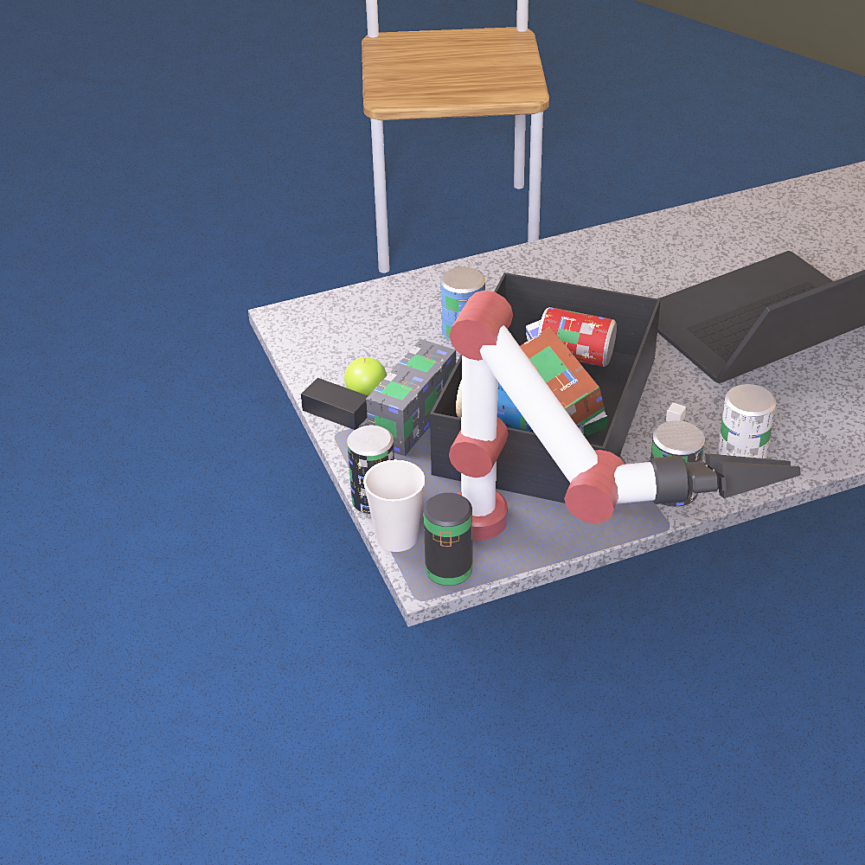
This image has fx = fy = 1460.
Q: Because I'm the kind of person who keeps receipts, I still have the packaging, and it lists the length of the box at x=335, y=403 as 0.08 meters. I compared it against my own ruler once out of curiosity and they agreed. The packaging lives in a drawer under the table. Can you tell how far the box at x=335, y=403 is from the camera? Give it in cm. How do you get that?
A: Real size = 8.0 cm (as stated)
Edges: (304, 391), (367, 415)
Size in pixels = sqrt((367 - 304)**2 + (415 - 391)**2) = 67 px
Depth = focal length * real size / size in pixels = 1460 * 8.0 / 67 = 174.3 cm
